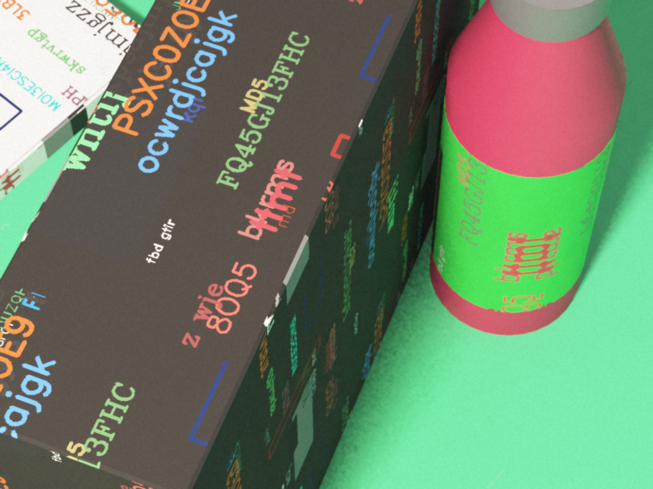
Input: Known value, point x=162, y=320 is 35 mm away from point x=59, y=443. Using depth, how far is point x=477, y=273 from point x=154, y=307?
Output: 162 mm
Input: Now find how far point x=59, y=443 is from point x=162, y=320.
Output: 35 mm
